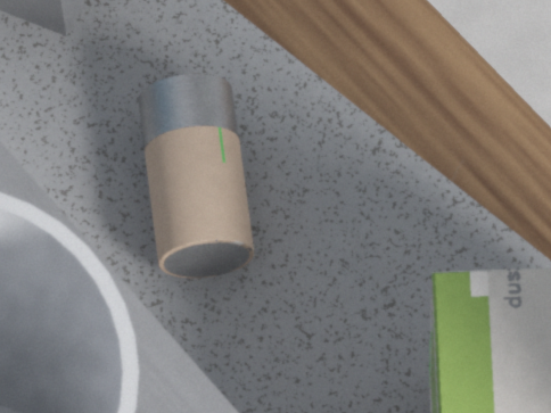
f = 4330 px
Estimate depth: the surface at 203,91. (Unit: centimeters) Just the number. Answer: 117.5
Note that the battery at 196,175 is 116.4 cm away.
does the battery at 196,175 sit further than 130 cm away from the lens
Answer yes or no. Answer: No
